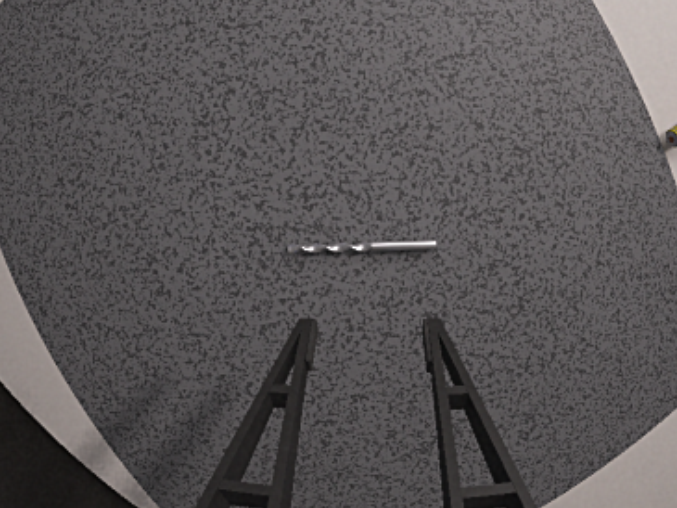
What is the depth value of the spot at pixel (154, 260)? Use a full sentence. In camera coordinates, the spot at pixel (154, 260) has a depth of 18.3 cm.
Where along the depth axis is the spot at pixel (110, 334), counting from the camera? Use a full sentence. The spot at pixel (110, 334) is at a depth of 18.8 cm.
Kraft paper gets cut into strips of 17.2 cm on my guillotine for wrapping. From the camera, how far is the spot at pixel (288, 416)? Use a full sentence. The camera is separated from the spot at pixel (288, 416) by 8.5 cm.
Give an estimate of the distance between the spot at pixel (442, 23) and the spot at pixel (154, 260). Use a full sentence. The vector from the spot at pixel (442, 23) to the spot at pixel (154, 260) has a length of 17.2 cm.
